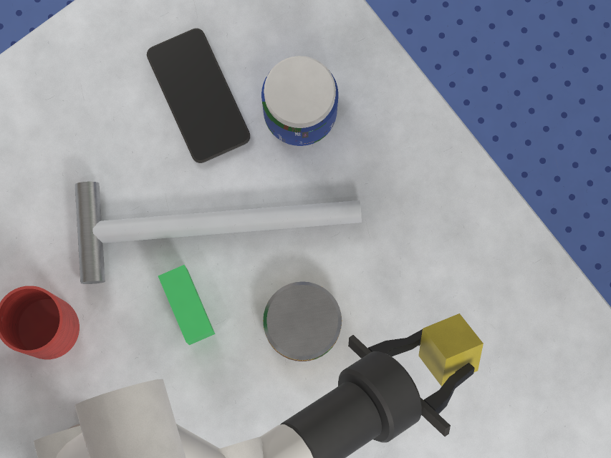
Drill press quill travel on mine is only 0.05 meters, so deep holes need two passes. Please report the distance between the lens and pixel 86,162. 1.62 meters.
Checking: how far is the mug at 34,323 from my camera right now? 1.59 meters.
